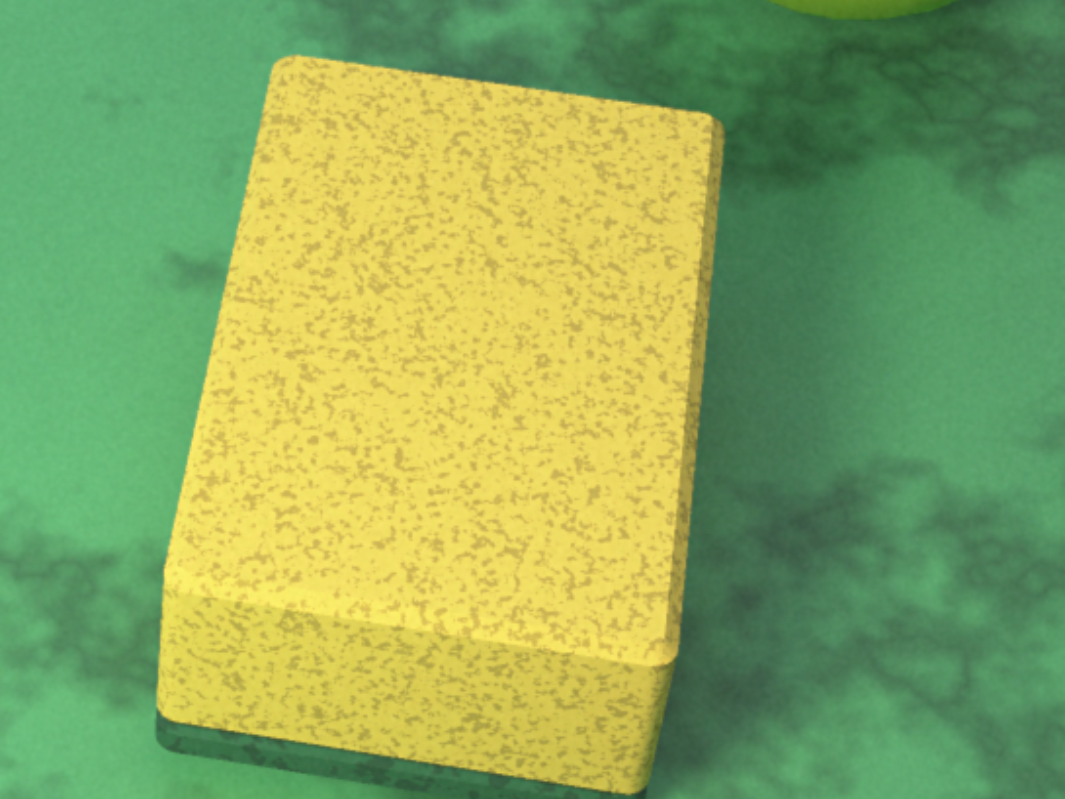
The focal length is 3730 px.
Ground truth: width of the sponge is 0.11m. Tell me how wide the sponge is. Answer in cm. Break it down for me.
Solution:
Real size ≈ 11.0 cm (as stated)
So the width is 11.0 cm.
